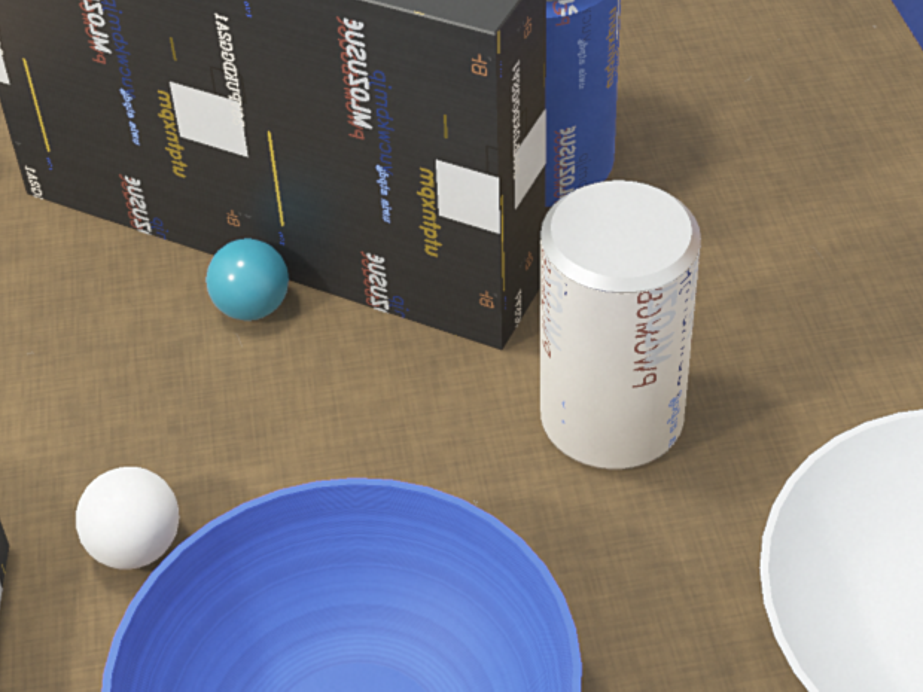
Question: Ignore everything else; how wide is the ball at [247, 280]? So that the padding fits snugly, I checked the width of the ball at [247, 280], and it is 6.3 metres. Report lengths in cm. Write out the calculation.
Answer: 6.3 metres can't be right, so I'll go by the picture.
Depth ≈ 79.4 cm
Edges: (207, 279), (288, 279)
Size in pixels = 288 - 207 = 81 px
Focal length ≈ 1650 px
True size = depth × size in pixels / focal length = 79.4 × 81 / 1650 = 3.9 cm
